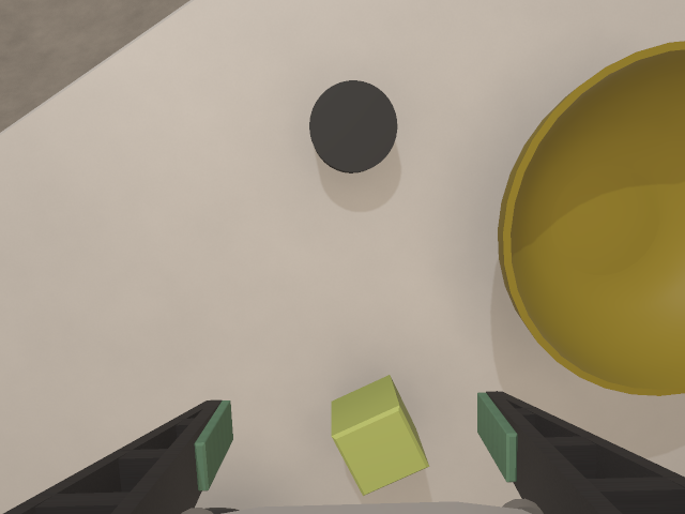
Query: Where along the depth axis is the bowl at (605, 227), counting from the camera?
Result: 0.207 metres
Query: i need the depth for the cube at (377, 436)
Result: 0.189 metres
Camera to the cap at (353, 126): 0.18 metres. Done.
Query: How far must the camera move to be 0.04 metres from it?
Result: 0.14 metres
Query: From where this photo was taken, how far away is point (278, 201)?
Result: 0.201 metres
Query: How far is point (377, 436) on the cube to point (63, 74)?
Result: 0.778 metres
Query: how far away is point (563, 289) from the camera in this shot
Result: 0.205 metres
